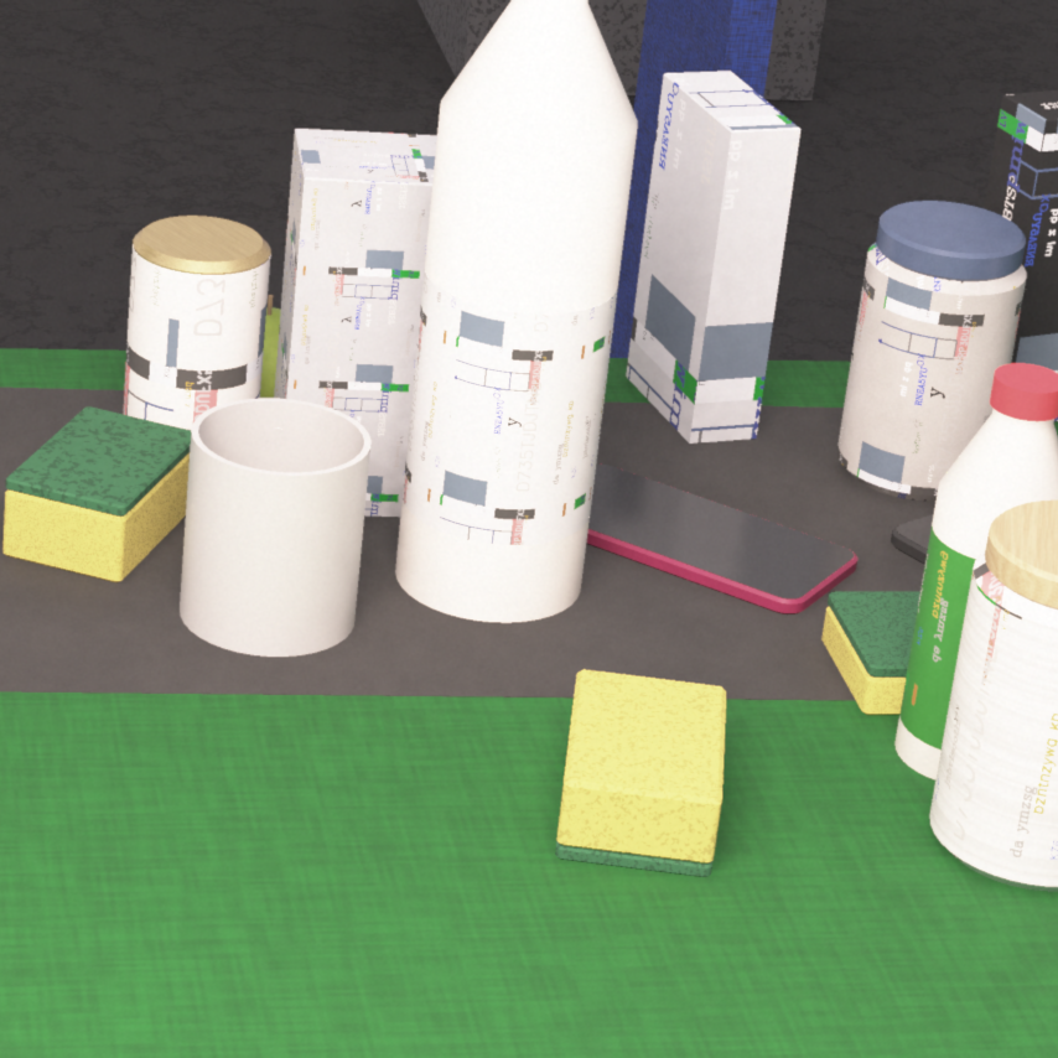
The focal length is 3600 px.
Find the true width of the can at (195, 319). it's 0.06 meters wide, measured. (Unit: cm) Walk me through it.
Physical size = 6.0 cm (from the question)
No estimate is needed, so the answer is 6.0 cm.
